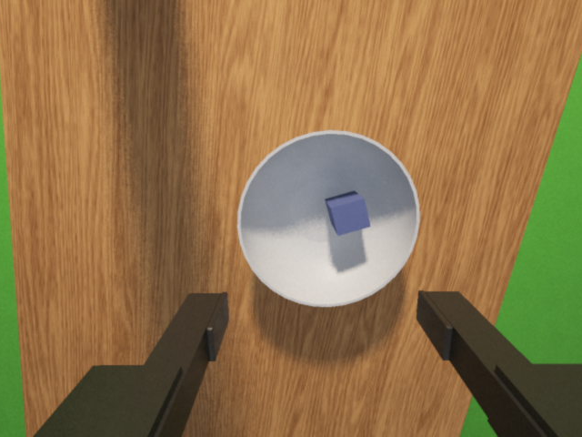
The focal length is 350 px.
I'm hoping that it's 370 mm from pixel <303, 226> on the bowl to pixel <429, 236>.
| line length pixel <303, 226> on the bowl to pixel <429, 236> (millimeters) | 152 |
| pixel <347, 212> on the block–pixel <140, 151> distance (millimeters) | 232 |
